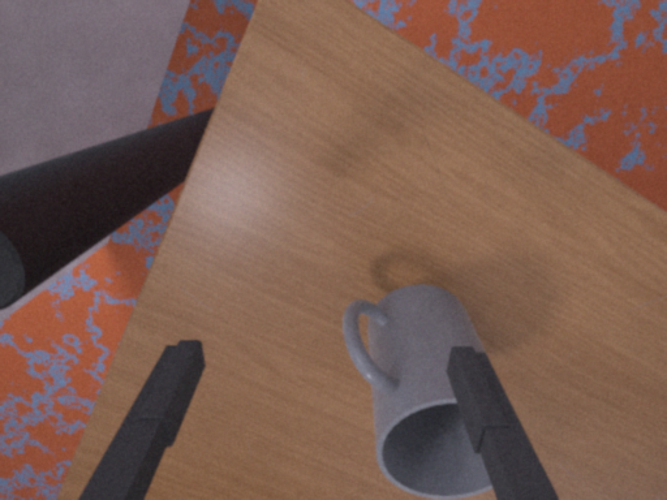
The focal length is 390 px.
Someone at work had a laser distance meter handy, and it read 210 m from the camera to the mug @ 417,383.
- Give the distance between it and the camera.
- 210 m can't be right. It looks like about 209 mm.
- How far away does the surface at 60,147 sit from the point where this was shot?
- around 704 mm
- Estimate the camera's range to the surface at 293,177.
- around 262 mm
